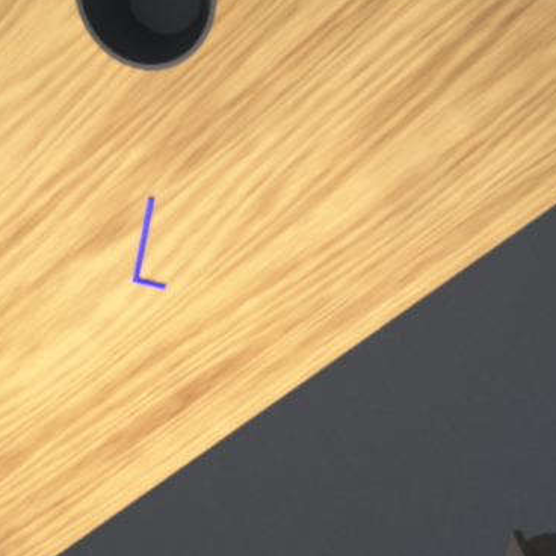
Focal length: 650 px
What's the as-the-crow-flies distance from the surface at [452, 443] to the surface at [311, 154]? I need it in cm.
129
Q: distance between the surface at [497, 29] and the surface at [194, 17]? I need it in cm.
20
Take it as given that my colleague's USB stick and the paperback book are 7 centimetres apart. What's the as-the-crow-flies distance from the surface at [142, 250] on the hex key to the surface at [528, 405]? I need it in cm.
132
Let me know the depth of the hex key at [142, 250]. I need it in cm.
49
